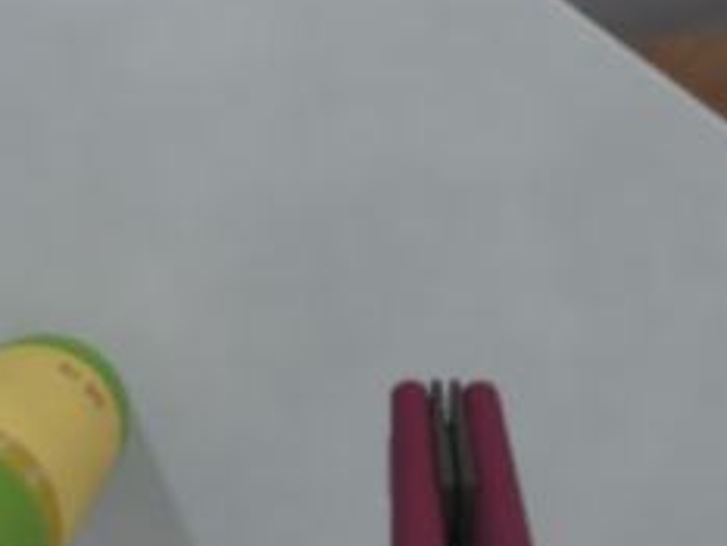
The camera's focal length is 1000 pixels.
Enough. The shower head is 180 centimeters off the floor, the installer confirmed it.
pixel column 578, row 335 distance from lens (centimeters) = 29.9
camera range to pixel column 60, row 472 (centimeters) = 22.5
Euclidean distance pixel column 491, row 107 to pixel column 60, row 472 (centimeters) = 15.2
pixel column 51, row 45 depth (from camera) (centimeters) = 27.8
